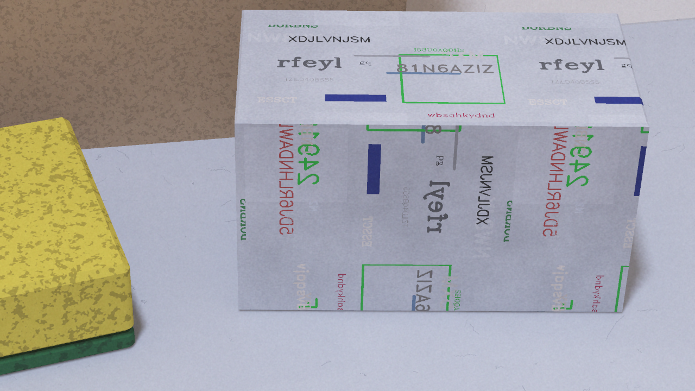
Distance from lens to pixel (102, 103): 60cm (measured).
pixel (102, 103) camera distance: 60cm.
